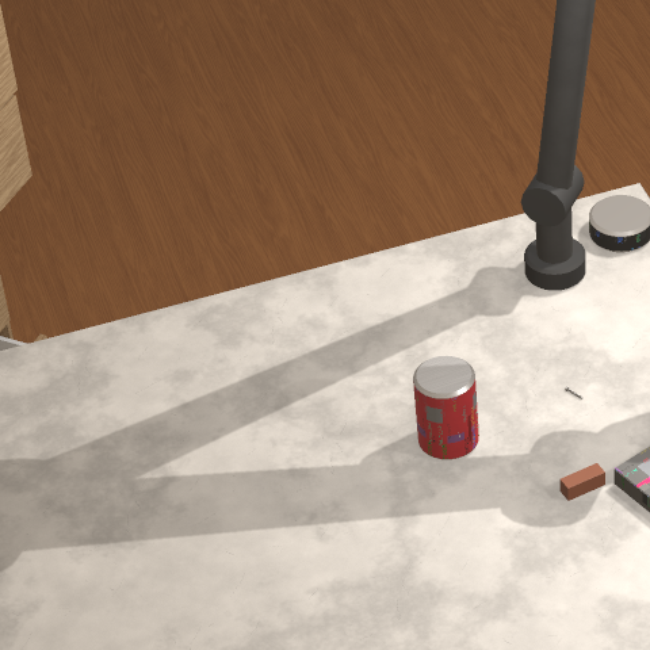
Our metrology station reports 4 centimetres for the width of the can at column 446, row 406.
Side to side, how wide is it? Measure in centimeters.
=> 4 centimetres
